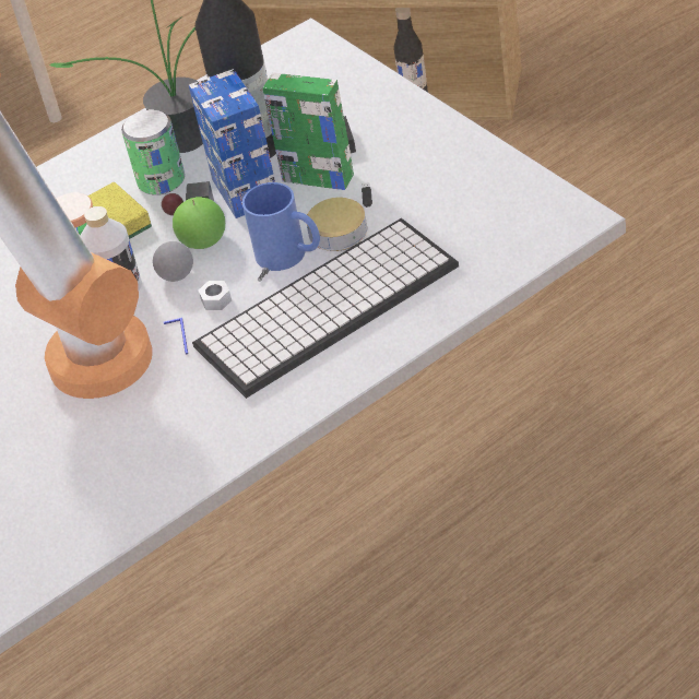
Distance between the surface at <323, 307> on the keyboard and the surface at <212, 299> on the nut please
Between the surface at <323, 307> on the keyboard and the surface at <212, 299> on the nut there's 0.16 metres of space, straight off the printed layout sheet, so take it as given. 0.16 metres
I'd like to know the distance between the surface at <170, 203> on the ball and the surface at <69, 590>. about 0.68 metres
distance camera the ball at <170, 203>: about 2.46 metres
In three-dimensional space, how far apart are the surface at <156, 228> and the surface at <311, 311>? about 0.33 metres
